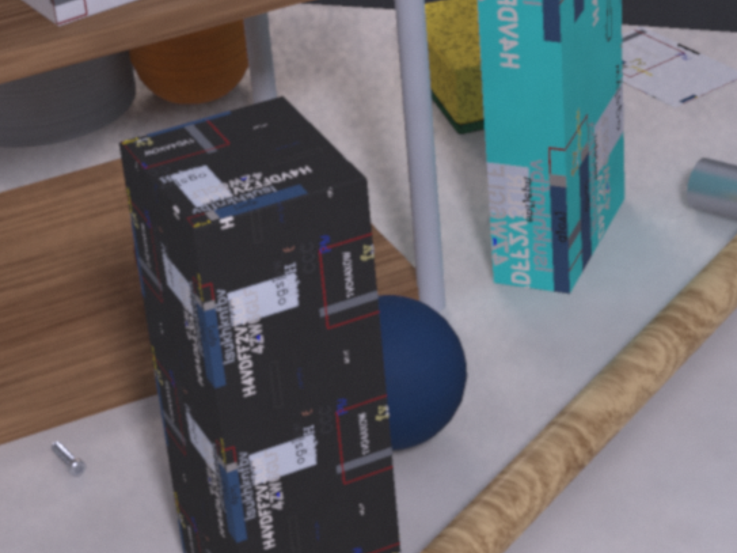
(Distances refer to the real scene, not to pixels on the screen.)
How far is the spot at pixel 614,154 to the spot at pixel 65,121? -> Approx. 31.7 cm.
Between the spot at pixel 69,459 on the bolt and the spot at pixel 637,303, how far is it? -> Approx. 28.2 cm.
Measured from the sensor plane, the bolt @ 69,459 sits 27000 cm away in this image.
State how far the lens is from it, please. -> That 27000 cm doesn't fit this picture. I'd estimate 103.9 cm.
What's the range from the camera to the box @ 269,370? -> Approx. 86 cm.
